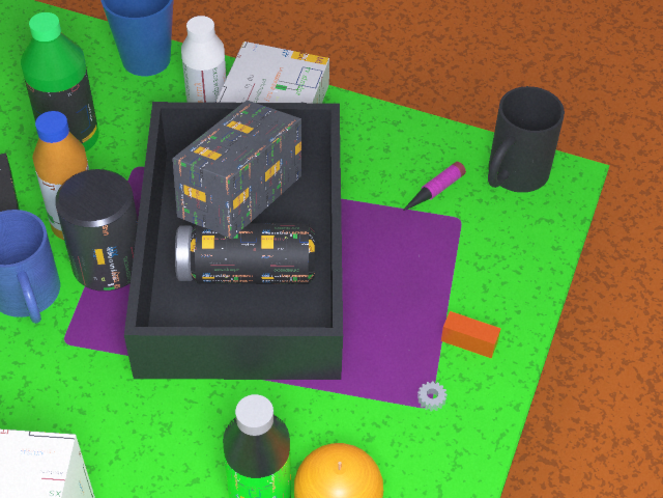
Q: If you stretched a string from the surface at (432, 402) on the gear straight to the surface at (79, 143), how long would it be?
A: ~43cm
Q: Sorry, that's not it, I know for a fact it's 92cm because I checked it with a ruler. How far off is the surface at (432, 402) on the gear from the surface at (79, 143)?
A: 92cm
